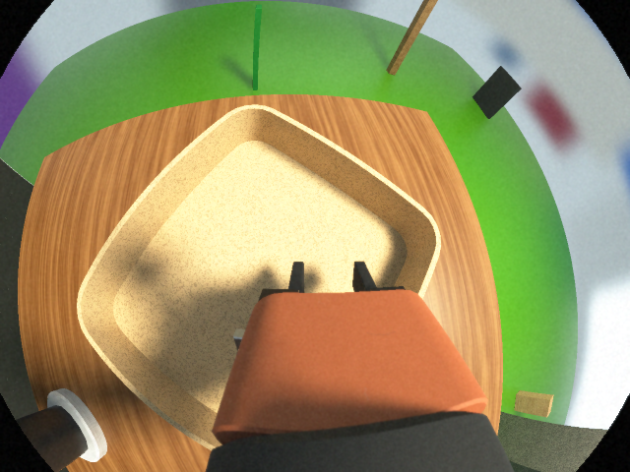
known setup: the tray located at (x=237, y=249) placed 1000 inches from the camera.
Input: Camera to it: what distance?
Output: About 6.6 inches, going by the photo. Is 1000 inches a typo?
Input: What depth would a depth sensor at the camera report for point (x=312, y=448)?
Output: Roughly 0.8 inches.
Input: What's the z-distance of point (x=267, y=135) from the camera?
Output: Roughly 7.5 inches.
